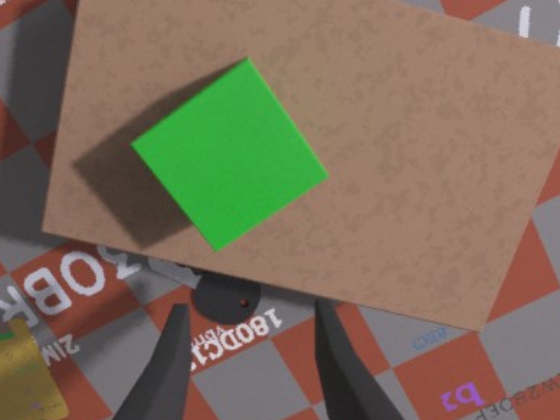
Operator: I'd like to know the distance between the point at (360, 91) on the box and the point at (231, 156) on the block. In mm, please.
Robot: 48 mm
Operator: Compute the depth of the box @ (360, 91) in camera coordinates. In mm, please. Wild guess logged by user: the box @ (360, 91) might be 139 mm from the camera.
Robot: 138 mm
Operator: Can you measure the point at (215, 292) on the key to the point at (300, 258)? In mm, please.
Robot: 76 mm
